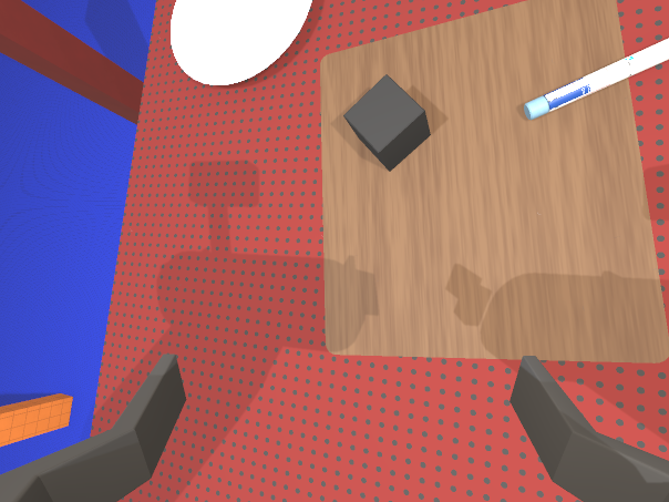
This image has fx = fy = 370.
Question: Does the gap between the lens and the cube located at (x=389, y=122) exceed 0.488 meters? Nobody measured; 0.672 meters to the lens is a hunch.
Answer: no

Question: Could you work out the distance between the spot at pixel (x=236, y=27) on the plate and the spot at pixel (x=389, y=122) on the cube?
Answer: Somewhere around 0.256 meters.

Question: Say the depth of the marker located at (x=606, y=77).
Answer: Somewhere near 0.283 meters.

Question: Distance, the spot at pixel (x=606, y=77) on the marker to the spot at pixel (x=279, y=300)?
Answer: Looks like 0.329 meters.

